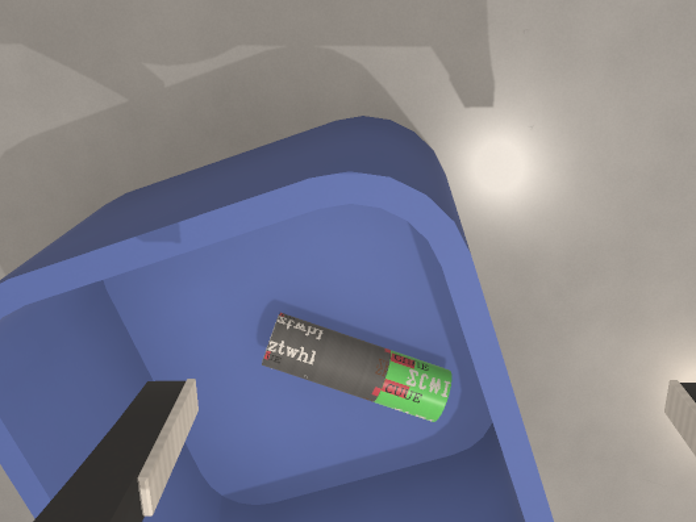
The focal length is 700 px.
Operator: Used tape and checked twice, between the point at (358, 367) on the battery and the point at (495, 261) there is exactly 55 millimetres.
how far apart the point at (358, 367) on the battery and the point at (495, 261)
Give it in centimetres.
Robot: 5.5 cm
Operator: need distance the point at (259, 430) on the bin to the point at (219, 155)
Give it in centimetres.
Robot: 9.7 cm
